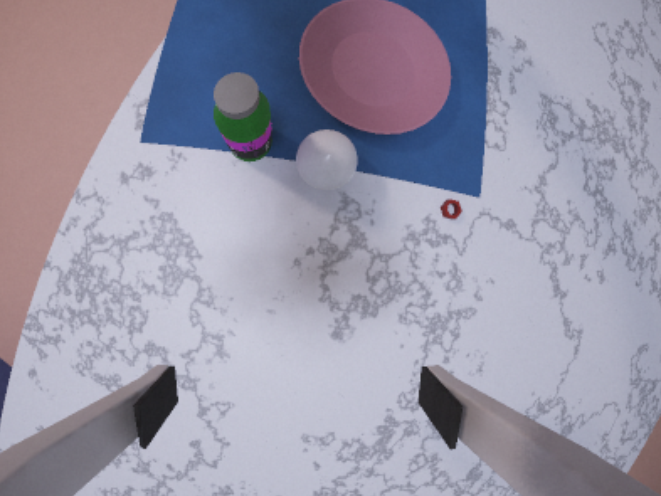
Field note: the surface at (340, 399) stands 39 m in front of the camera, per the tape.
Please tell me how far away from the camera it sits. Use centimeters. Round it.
Roughly 39 centimetres. The 39 m figure must have the wrong number or unit.
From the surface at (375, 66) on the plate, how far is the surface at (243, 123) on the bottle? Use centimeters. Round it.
20 centimetres.
